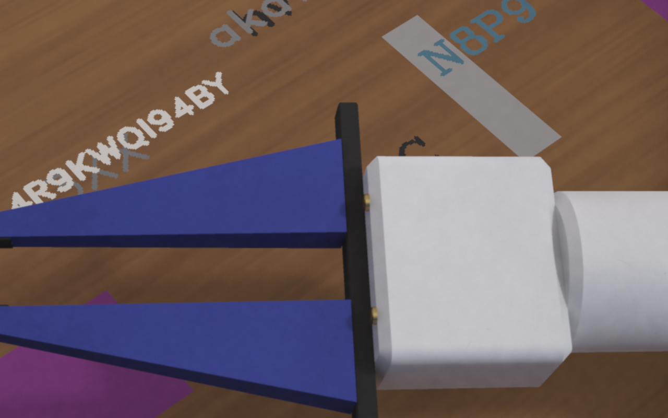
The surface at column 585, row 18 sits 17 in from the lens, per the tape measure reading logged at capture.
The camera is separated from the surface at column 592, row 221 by 11.8 in.
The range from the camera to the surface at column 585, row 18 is 17 in.
